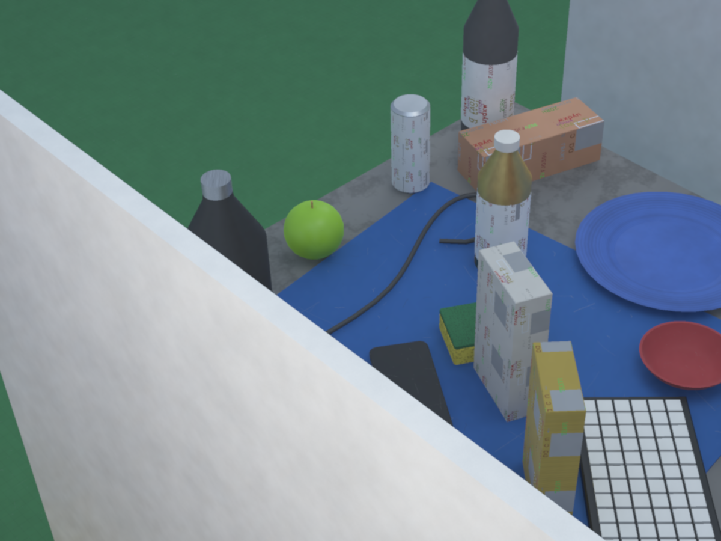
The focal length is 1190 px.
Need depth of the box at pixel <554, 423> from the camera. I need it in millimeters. The camera depth at the box at pixel <554, 423> is 1113 mm.
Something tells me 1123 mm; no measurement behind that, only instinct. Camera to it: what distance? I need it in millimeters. The distance between the lens and the box at pixel <554, 423> is 1113 mm.
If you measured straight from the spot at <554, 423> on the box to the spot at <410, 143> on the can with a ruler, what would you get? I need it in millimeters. Measured in 3D, the distance from the spot at <554, 423> on the box to the spot at <410, 143> on the can is 596 mm.
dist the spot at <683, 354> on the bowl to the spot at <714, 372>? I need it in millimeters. Measured point to point, the spot at <683, 354> on the bowl and the spot at <714, 372> are 43 mm apart.
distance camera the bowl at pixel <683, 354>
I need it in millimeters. The distance from the camera to the bowl at pixel <683, 354> is 1402 mm.
